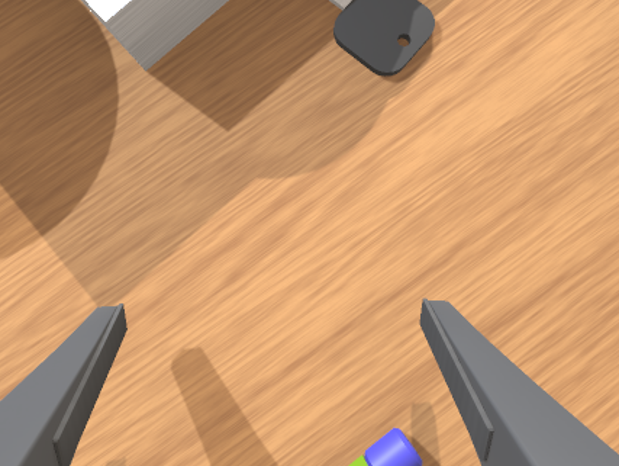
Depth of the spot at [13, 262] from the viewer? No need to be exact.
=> ~14 cm
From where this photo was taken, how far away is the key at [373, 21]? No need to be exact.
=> ~14 cm
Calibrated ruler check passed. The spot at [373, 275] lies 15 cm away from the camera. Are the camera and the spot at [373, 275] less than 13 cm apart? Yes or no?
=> no
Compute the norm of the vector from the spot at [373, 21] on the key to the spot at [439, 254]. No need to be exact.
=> ~8 cm
